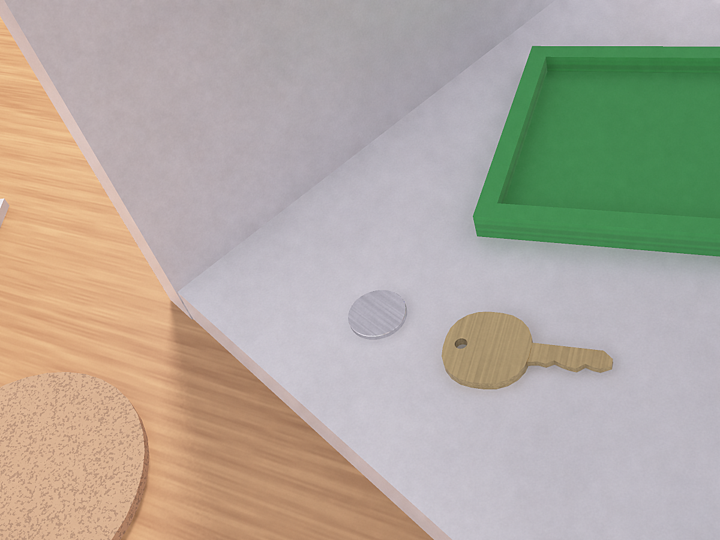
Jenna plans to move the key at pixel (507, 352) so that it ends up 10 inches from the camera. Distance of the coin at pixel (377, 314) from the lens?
12.2 inches
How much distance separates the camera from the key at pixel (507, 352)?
11.2 inches
